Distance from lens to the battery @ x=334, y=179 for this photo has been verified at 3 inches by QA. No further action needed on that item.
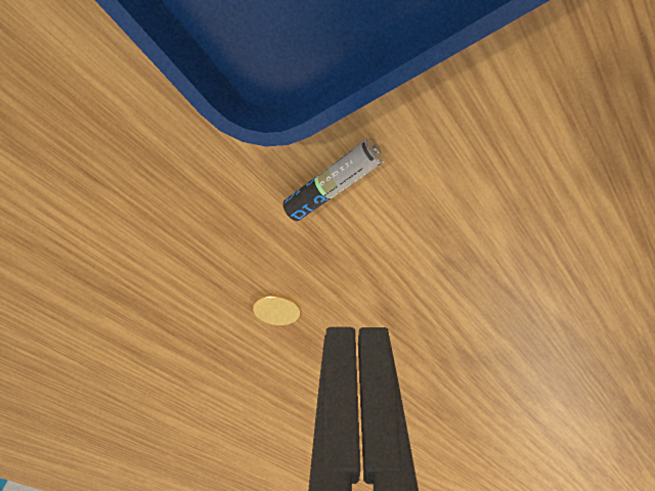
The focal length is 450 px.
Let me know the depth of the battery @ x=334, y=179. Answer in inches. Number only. 3
